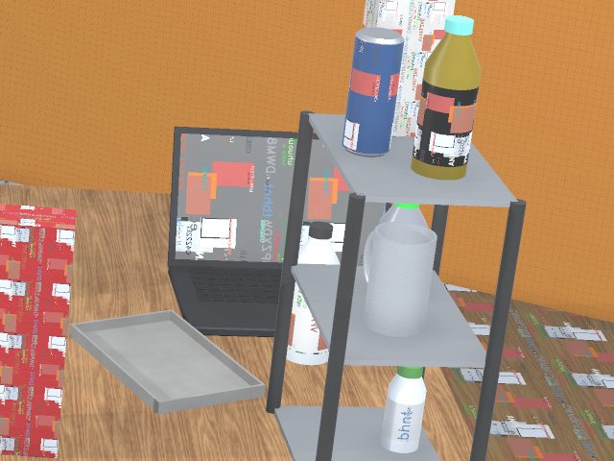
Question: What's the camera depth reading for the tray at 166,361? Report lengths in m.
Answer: 2.66

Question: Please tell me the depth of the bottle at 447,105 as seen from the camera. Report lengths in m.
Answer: 2.24

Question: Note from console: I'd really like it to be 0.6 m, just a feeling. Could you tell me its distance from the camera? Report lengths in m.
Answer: 2.24

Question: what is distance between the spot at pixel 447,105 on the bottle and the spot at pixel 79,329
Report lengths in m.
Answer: 0.68

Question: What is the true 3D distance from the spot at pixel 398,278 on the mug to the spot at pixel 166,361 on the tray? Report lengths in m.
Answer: 0.46

